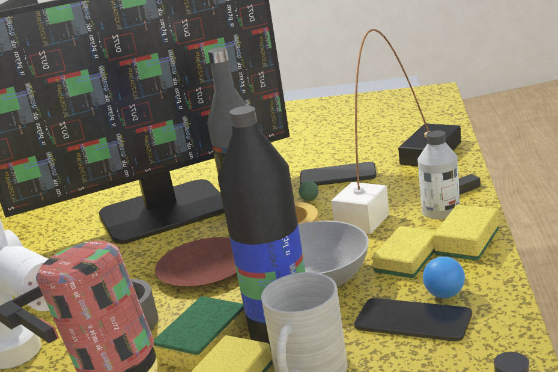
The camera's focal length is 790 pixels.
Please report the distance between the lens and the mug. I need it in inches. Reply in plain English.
The z-distance from the camera to the mug is 35.8 in.
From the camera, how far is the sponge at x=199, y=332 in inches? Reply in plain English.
Seen from the camera, the sponge at x=199, y=332 lies at a depth of 40.6 in.
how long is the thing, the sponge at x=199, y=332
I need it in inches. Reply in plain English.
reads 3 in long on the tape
The longest visible dimension of the sponge at x=199, y=332 is 3 in.
